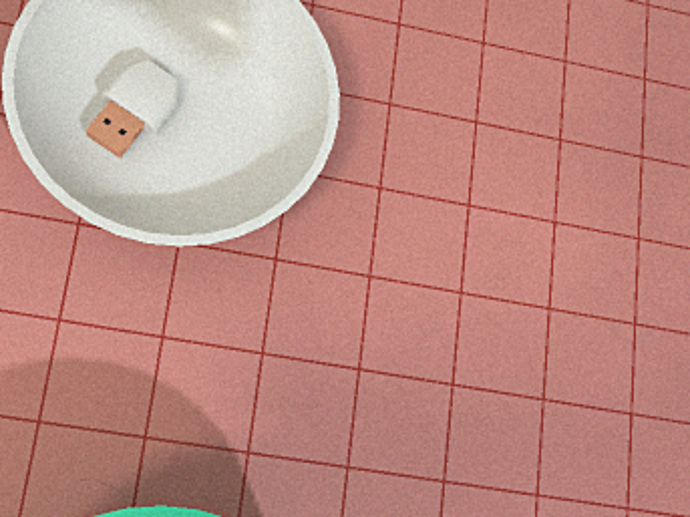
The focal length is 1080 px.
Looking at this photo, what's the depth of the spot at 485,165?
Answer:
About 0.348 metres.
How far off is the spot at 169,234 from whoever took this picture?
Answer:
About 0.297 metres.
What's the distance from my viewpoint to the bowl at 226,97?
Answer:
About 0.332 metres.
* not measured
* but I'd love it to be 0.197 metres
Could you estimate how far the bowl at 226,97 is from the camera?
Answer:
About 0.332 metres.
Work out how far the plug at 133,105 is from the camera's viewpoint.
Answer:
About 0.316 metres.
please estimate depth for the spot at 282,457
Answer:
About 0.307 metres.
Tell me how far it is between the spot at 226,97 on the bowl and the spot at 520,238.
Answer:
About 0.102 metres.
